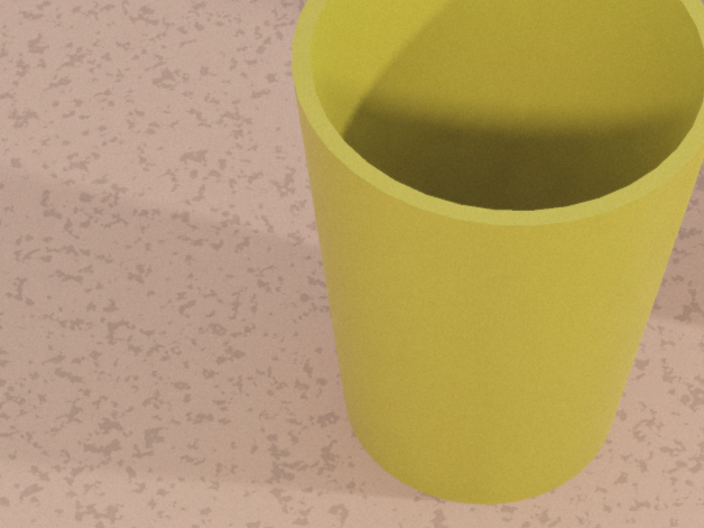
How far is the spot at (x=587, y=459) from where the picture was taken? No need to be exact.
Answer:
around 60 cm
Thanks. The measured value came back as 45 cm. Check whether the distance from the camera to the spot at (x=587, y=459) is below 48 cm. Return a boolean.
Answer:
true
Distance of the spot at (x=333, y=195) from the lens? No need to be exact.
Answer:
around 41 cm
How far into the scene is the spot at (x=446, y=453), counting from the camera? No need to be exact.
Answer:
around 44 cm
